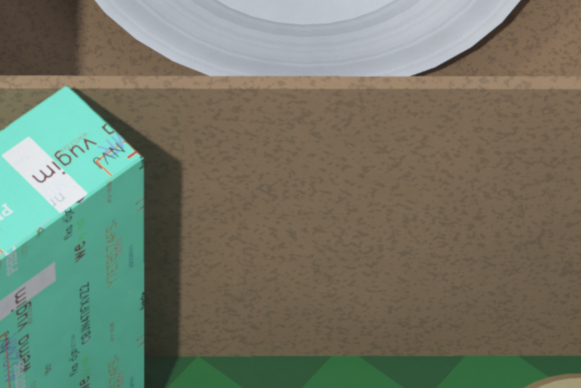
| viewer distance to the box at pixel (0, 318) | 93 cm. |
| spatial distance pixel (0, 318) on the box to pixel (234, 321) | 16.2 cm. |
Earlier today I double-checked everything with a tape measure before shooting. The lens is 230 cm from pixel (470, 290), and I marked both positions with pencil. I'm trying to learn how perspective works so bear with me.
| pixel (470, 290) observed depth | 230 cm. |
